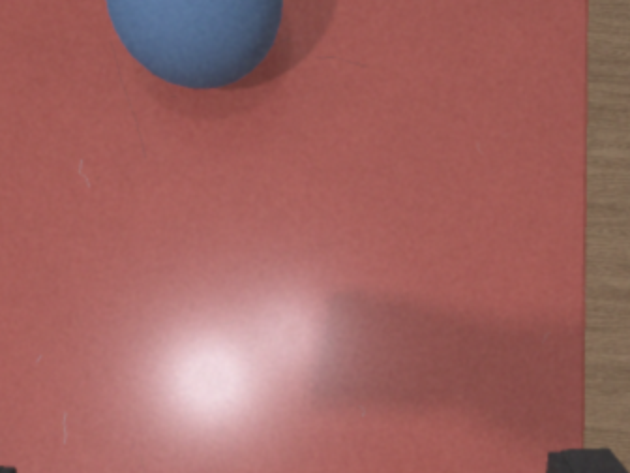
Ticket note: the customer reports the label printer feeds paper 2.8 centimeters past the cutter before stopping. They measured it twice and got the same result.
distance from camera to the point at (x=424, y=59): 25 centimeters.
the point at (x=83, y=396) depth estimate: 21.5 centimeters.
